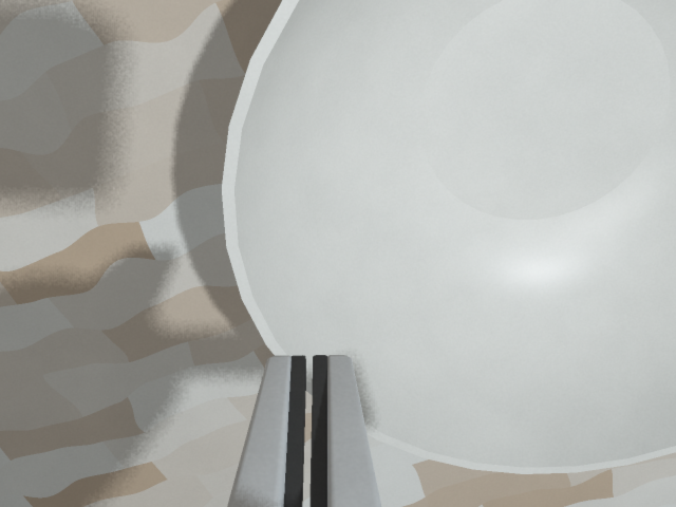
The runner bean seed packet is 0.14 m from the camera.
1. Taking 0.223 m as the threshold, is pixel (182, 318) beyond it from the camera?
Yes
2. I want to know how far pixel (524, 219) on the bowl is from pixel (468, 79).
0.055 m
